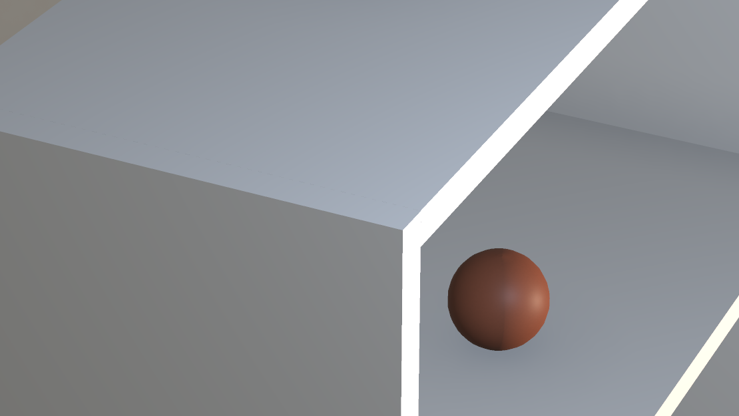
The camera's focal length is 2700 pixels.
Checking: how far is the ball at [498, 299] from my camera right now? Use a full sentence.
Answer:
The ball at [498, 299] has a depth from the camera of 110.9 cm.
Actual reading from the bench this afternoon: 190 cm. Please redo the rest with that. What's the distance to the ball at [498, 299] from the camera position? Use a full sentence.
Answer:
The ball at [498, 299] sits 190 cm from the camera.
